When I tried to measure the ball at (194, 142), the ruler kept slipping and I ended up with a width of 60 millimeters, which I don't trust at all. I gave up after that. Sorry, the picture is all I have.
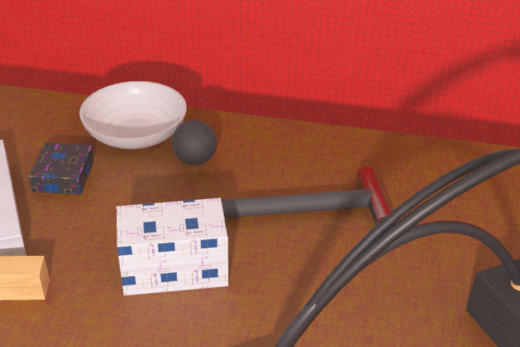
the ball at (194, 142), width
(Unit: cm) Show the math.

Distance ≈ 111.3 cm
Edge pixels: (172, 142), (216, 142)
Apparent span = 216 - 172 = 44 px
Focal length ≈ 770 px
True span = distance × apparent span / focal length = 111.3 × 44 / 770 = 6.4 cm
